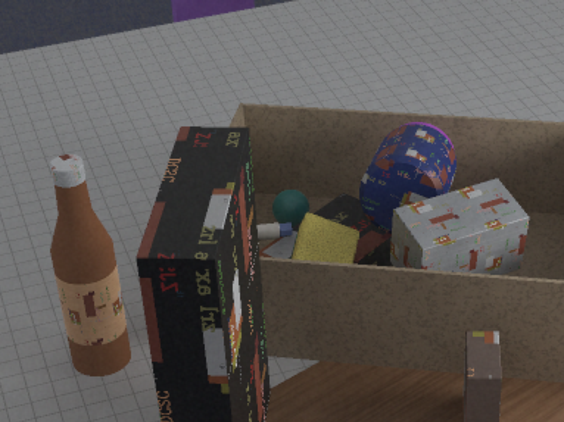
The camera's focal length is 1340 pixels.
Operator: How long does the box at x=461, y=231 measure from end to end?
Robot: It's about 0.4 ft long.
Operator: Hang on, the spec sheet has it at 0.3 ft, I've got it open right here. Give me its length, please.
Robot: 0.3 ft end to end.
